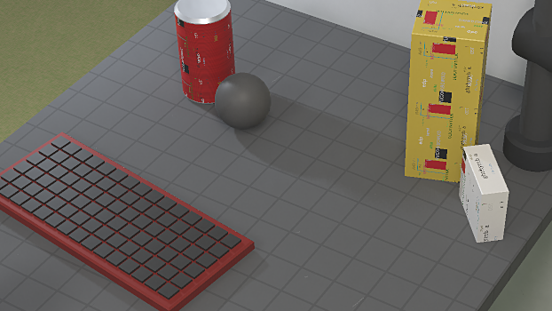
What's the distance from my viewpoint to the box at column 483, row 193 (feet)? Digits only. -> 4.3
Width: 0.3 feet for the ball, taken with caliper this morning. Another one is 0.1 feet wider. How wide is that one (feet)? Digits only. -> 0.4
